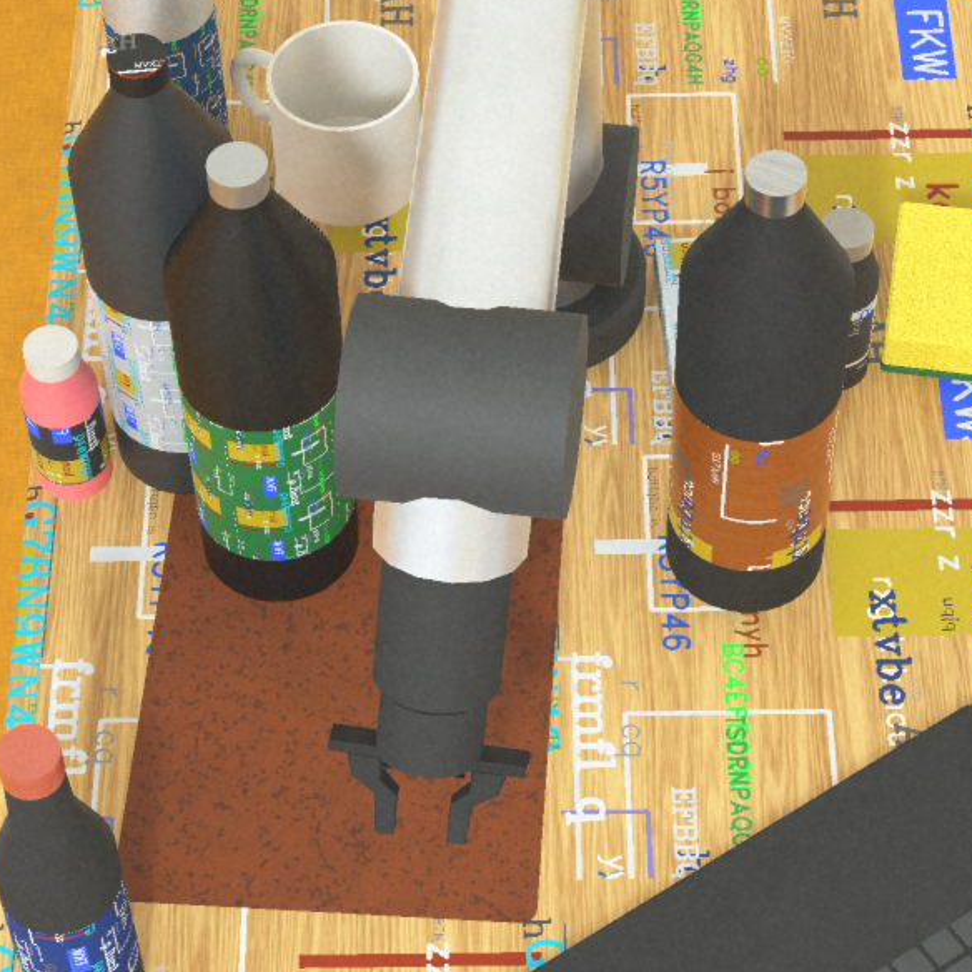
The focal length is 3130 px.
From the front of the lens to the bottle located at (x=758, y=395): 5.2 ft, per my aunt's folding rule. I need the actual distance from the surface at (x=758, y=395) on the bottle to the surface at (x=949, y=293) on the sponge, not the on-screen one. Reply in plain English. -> The Euclidean distance from the surface at (x=758, y=395) on the bottle to the surface at (x=949, y=293) on the sponge measures 0.9 ft.
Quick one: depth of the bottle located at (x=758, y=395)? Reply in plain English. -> The camera is separated from the bottle located at (x=758, y=395) by 5.2 ft.
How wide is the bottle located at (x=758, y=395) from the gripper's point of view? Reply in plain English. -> Measured across, the bottle located at (x=758, y=395) comes to 0.3 ft.
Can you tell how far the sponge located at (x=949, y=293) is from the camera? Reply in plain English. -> The sponge located at (x=949, y=293) sits 6 ft from the camera.
